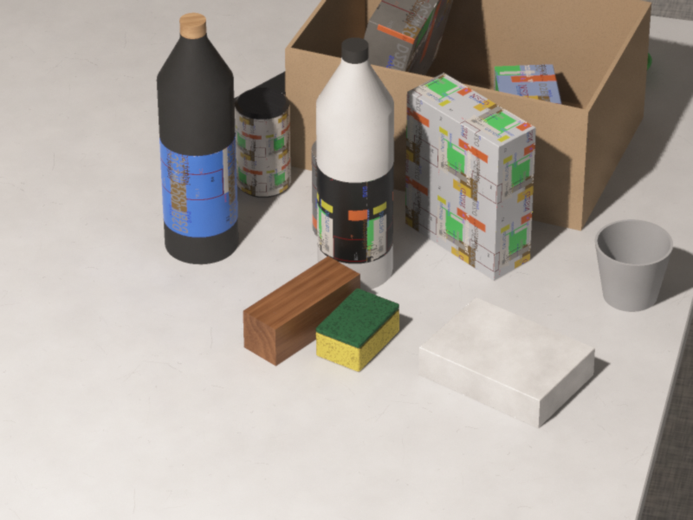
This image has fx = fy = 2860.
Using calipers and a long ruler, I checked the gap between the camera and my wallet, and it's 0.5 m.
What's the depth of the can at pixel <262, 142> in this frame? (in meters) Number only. 3.42
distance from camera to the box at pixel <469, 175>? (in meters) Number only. 3.29
